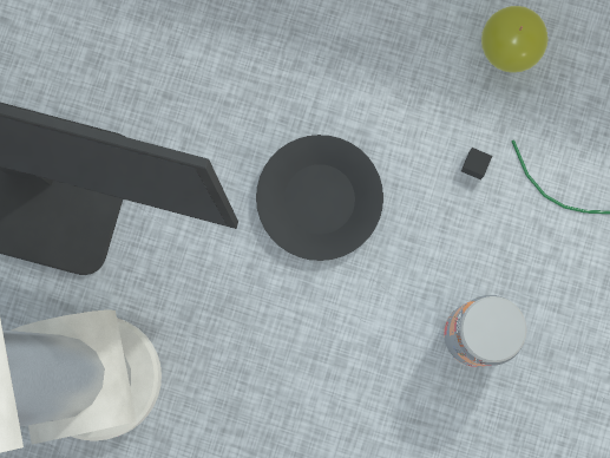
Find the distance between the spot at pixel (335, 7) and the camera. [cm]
~131.4 cm
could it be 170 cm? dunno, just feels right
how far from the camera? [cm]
~131.4 cm
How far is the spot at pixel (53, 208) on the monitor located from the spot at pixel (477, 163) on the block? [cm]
~48.9 cm
